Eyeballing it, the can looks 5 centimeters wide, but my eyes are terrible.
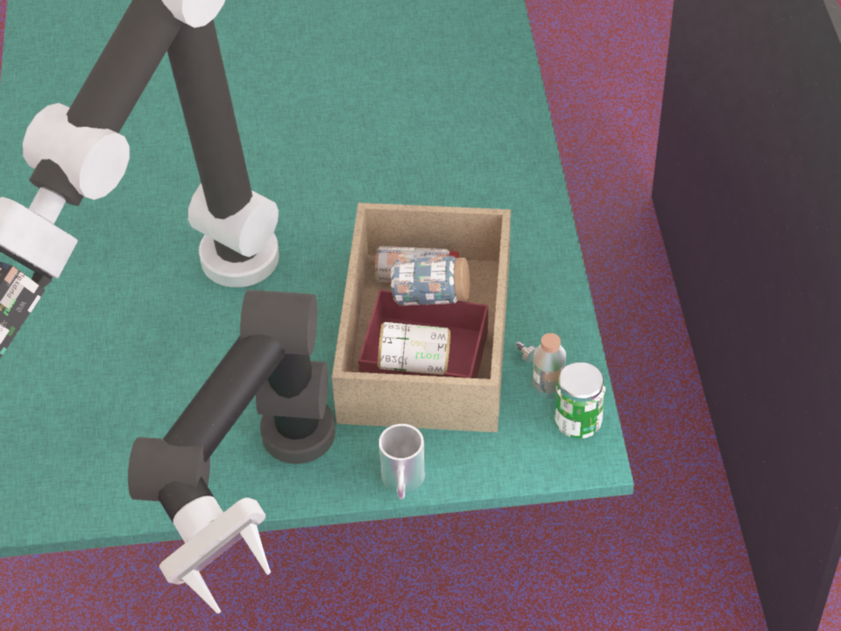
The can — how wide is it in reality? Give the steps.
Depth ≈ 266.0 cm
Edges: (411, 370), (416, 325)
Size in pixels = sqrt((416 - 411)^2 + (370 - 325)^2) = 45 px
Focal length ≈ 1690 px
Real size = depth * size in pixels / focal length = 266.0 * 45 / 1690 = 7.1 cm
